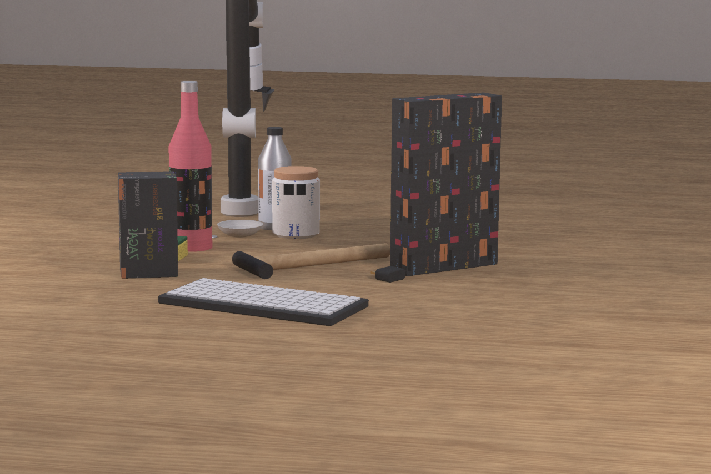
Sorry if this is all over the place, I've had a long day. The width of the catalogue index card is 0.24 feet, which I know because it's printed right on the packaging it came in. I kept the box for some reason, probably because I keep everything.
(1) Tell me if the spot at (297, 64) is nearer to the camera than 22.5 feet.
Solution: yes
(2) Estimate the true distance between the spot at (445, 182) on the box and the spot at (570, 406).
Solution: ~2.5 feet
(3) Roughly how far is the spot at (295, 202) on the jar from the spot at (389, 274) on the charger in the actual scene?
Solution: ~1.3 feet
